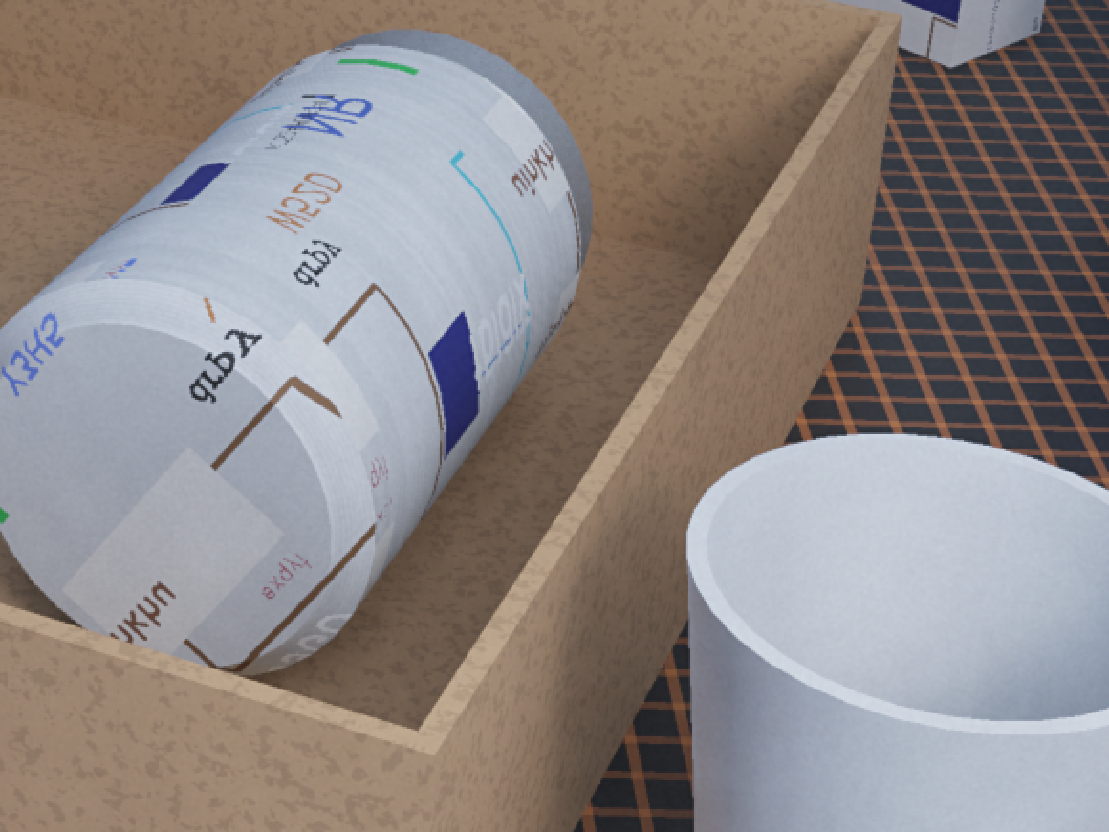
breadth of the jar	3.1 inches
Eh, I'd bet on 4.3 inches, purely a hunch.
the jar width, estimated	3.1 inches
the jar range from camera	19.6 inches
